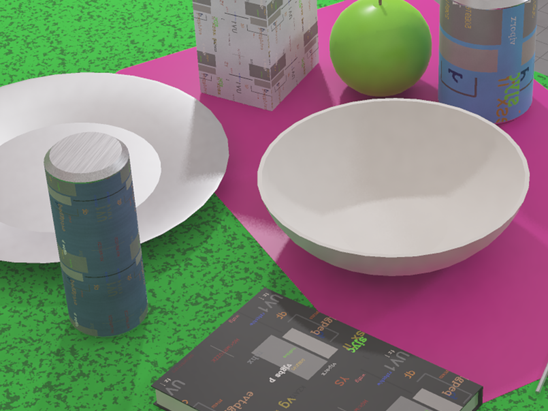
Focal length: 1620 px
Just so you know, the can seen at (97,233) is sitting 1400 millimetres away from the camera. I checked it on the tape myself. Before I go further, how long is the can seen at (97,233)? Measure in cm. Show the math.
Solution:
Distance from the camera = 140.0 cm (from the question)
Opposite edges: (82, 133), (115, 336)
Apparent size = √((115 - 82)² + (336 - 133)²) = 206 px
Physical size = distance from the camera · apparent size / focal length = 140.0 · 206 / 1620 = 17.8 cm
